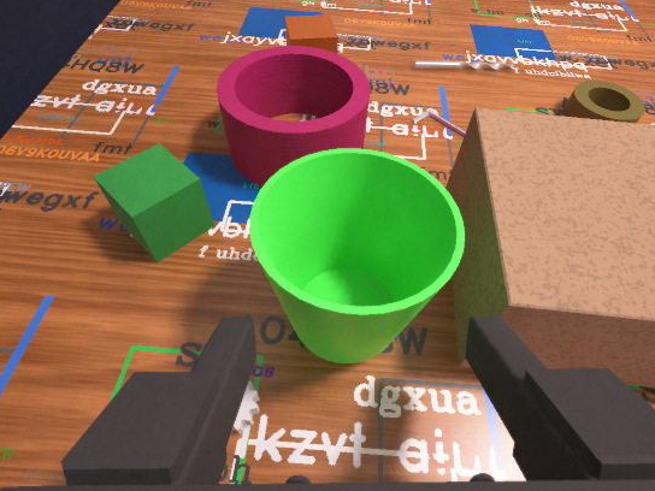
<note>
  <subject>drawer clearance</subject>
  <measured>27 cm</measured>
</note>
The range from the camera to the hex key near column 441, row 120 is 31.8 cm.
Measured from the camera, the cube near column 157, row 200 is 20.9 cm away.
